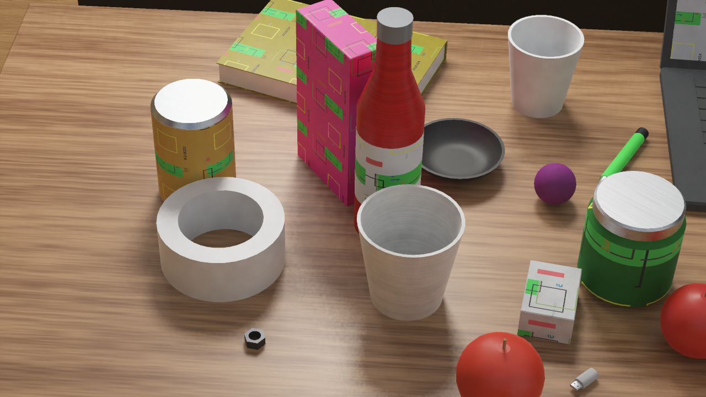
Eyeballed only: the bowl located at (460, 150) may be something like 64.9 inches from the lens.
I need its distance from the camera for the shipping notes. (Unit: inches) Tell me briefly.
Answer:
Relative to the camera, the bowl located at (460, 150) sits at a depth of 52.7 inches.
